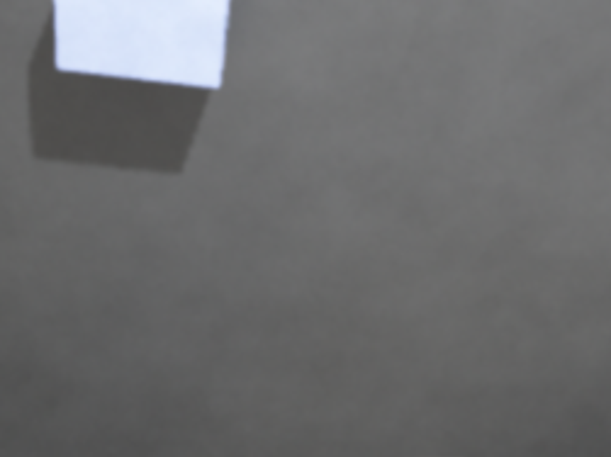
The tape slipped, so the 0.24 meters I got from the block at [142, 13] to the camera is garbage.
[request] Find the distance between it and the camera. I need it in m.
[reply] 0.331
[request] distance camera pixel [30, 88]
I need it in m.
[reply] 0.402
